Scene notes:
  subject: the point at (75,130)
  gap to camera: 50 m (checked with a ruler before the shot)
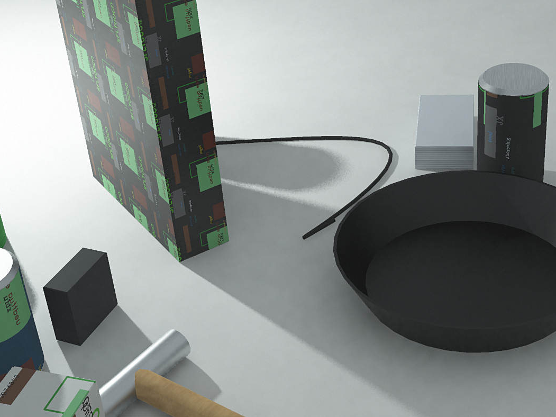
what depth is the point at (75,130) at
That 50 m doesn't fit this picture. I'd estimate 49.8 in.

